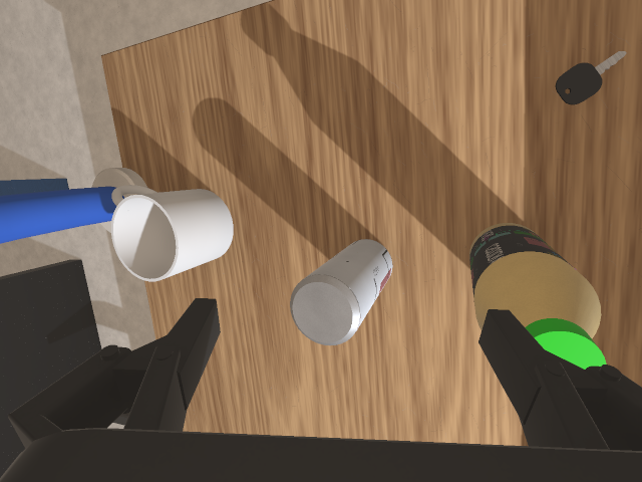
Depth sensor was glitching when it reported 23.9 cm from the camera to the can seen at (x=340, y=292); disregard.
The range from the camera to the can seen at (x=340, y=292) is 23.2 cm.
